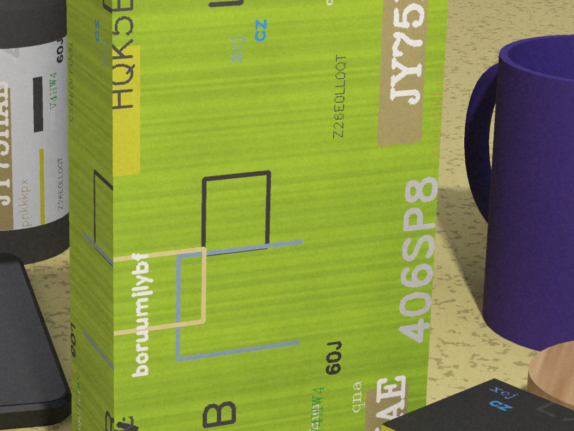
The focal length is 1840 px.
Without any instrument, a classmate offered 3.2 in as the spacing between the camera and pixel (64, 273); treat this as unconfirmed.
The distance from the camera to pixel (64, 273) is 28.1 in.
